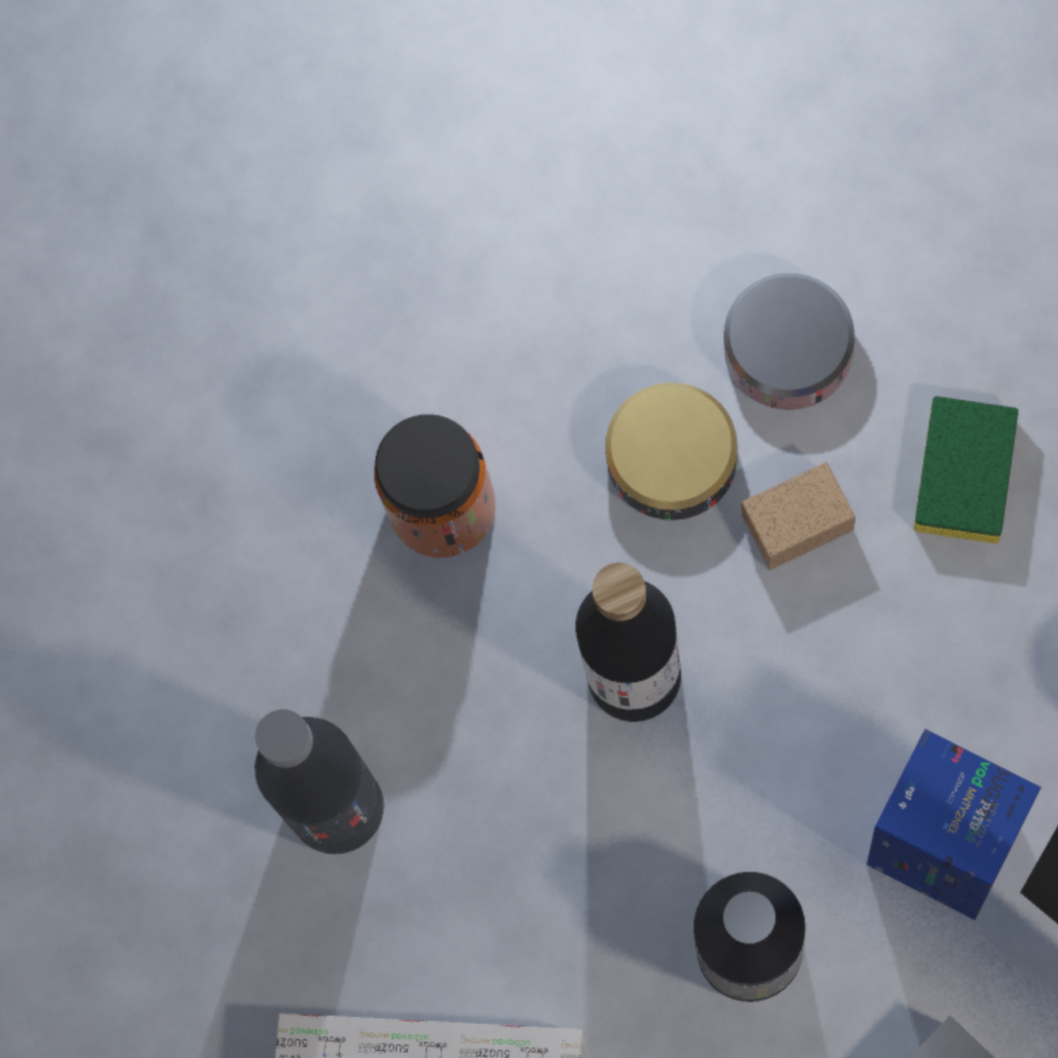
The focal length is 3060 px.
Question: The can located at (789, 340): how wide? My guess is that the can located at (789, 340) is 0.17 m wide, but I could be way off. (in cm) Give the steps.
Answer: Distance ≈ 197.5 cm
Endpoints: (724, 342), (853, 342)
Apparent size = 853 - 724 = 129 px
Actual size = distance · apparent size / focal length = 197.5 · 129 / 3060 = 8.3 cm
